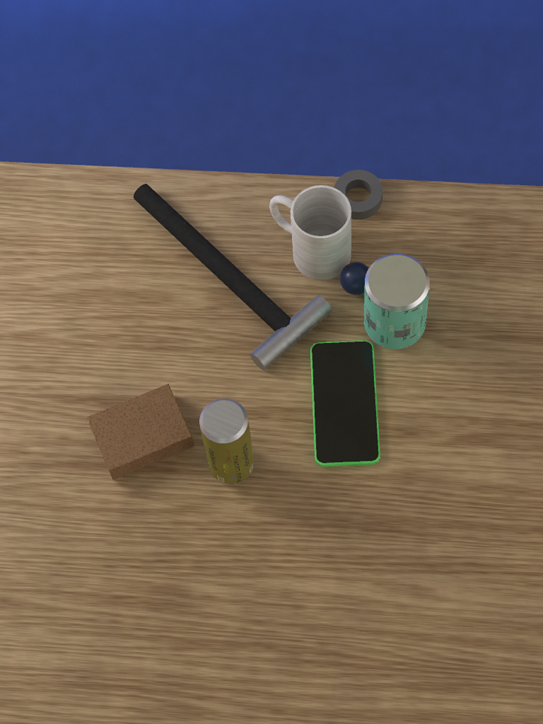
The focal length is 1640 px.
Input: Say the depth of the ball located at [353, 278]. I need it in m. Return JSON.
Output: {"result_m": 2}
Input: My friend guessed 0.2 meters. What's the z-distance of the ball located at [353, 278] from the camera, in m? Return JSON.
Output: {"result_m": 2}
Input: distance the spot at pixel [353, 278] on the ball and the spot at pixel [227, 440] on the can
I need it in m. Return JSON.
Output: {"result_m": 0.3}
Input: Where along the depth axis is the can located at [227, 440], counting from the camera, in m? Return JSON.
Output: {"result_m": 1.8}
